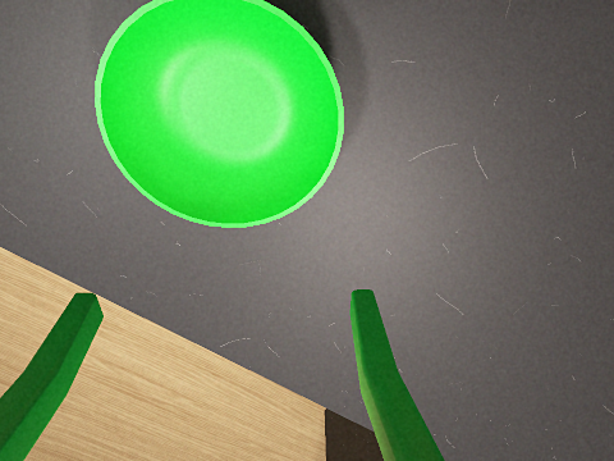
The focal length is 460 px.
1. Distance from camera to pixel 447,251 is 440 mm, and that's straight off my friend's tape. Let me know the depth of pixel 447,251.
440 mm.
